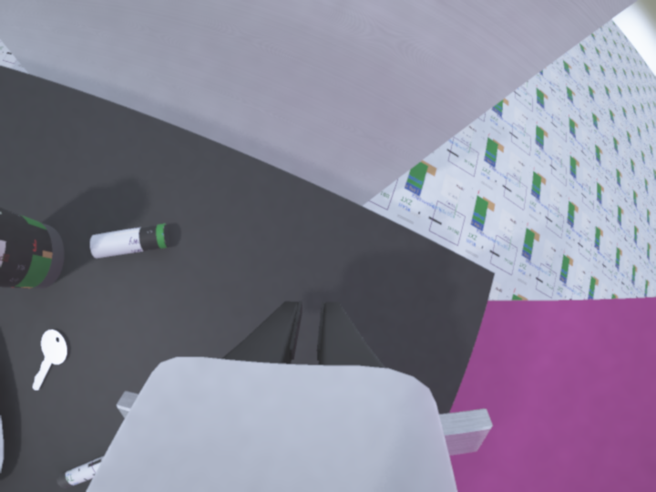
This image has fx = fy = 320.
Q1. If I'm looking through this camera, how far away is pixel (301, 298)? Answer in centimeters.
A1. About 19.1 centimetres from the camera.

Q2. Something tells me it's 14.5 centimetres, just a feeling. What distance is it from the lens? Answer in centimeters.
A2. Roughly 19.1 centimetres from the viewpoint.

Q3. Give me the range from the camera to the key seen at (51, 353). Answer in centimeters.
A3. Looks like 14.4 centimetres.

